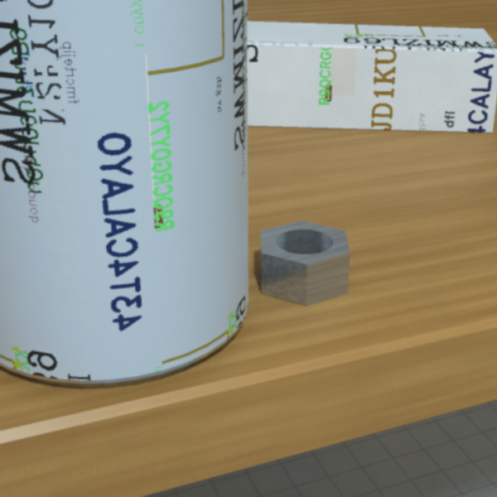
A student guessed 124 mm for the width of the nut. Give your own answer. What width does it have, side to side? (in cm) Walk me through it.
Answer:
Depth ~ 26.0 cm
Edge pixels: (260, 262), (349, 262)
Size in pixels = 349 - 260 = 89 px
Focal length ~ 900 px
Physical size = depth * size in pixels / focal length = 26.0 * 89 / 900 = 2.6 cm
